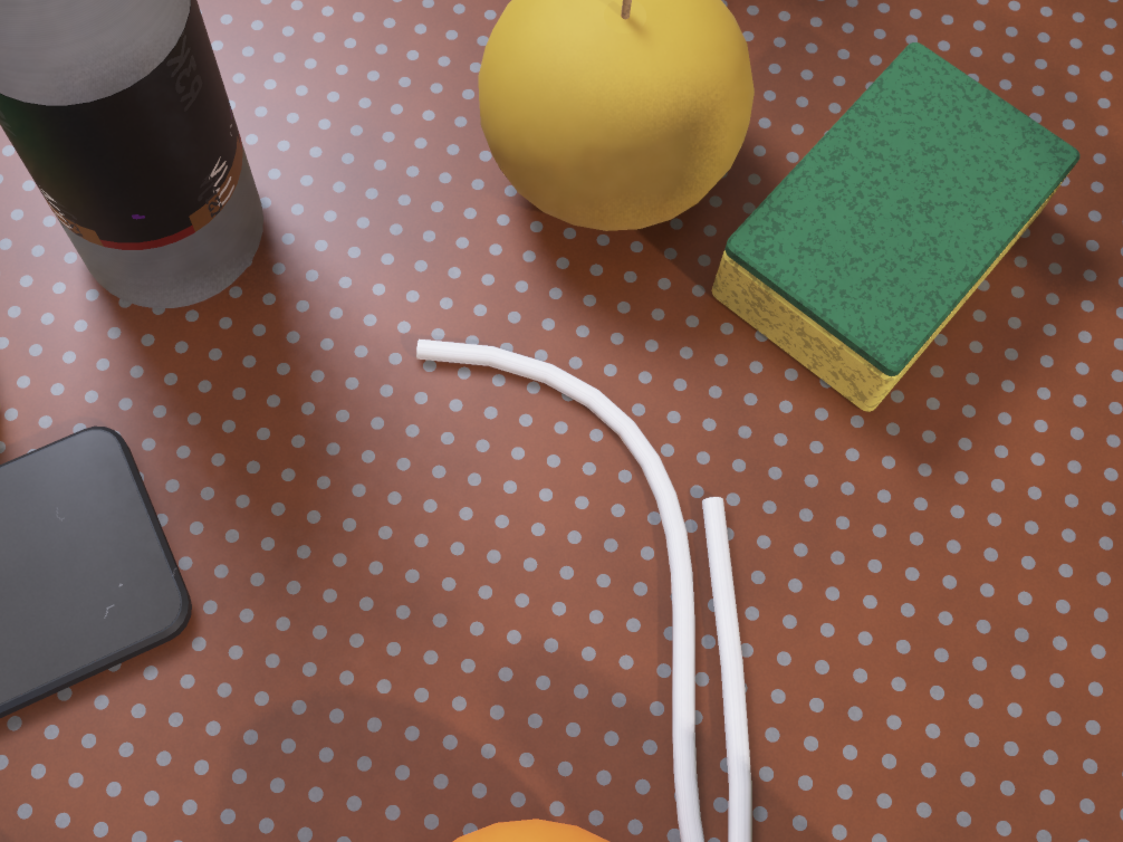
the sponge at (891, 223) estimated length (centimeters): 10.3
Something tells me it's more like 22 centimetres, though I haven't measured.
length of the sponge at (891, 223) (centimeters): 10.3
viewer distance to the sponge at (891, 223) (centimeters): 41.7
